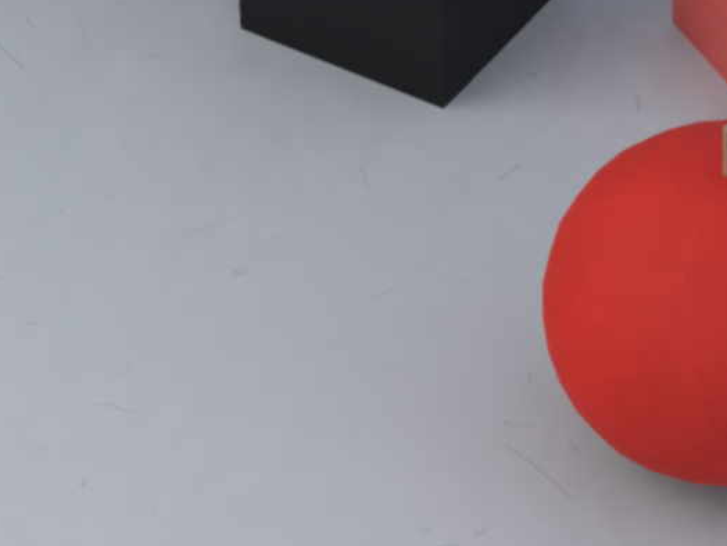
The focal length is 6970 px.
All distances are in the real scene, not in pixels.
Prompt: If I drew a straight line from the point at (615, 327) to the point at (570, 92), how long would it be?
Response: 13 cm

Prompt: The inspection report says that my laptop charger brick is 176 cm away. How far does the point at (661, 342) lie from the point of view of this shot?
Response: 122 cm

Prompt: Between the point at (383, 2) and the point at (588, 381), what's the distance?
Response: 13 cm

